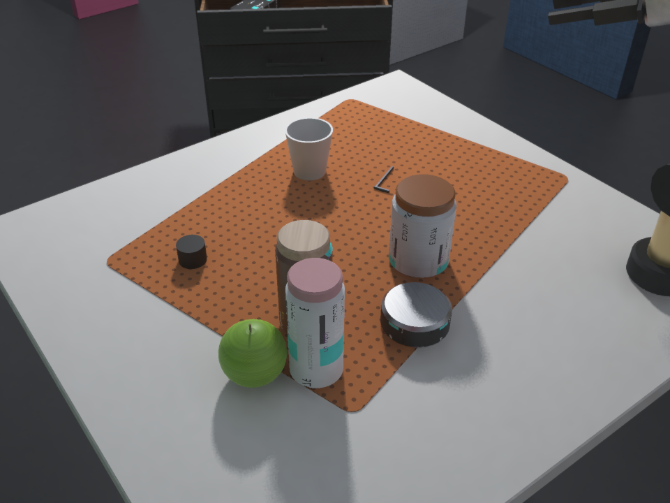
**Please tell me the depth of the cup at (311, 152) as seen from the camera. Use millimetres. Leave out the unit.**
1120

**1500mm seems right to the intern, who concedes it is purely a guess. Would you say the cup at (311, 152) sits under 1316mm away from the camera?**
yep

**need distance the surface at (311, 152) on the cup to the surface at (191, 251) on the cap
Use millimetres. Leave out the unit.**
255

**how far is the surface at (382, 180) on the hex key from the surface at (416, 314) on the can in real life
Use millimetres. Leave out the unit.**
326

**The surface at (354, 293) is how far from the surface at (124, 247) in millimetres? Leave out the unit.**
332

